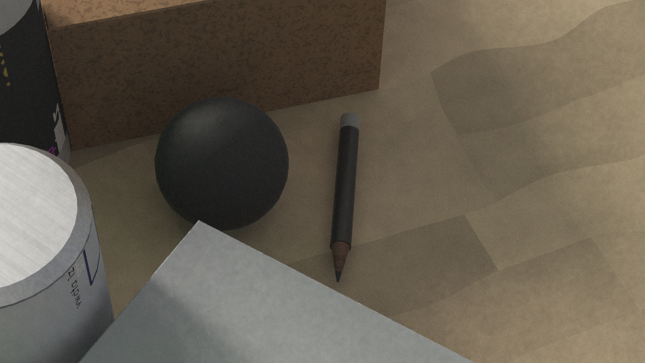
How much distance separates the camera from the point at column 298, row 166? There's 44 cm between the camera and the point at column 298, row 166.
Using the given value, 44 cm.

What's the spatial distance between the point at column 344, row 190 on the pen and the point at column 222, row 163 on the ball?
It comes to 5.4 cm.

